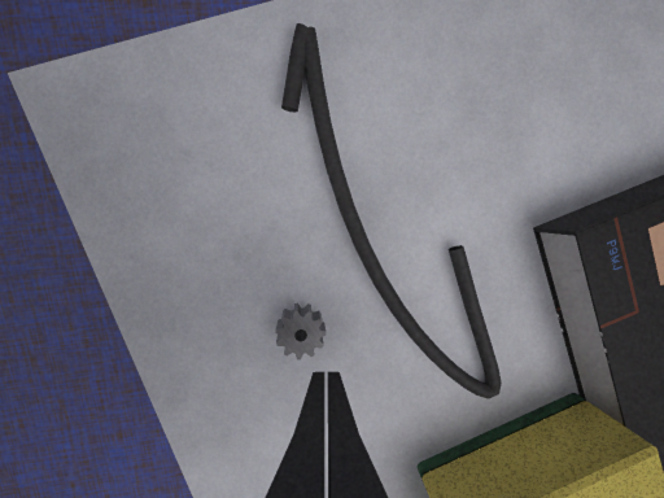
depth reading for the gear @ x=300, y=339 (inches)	5.3
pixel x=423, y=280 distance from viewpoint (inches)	5.7
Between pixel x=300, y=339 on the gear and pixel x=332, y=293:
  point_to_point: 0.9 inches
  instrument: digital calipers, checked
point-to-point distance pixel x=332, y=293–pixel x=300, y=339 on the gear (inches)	0.9
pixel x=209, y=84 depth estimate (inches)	4.6
